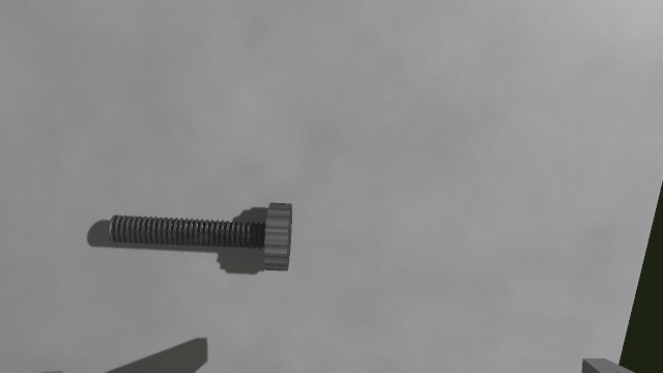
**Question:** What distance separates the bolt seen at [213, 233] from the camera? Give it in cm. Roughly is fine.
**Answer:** 21cm from the camera.

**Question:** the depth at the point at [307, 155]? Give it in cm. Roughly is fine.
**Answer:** Roughly 23cm from the viewpoint.

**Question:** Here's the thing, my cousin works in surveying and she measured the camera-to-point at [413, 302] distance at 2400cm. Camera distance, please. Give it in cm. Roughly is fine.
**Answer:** That 2400cm doesn't fit this picture. I'd estimate 24cm.

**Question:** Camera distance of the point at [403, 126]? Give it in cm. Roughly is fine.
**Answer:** Looks like 22cm.

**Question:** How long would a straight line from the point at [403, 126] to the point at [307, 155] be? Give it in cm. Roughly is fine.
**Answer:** They're about 4cm apart.

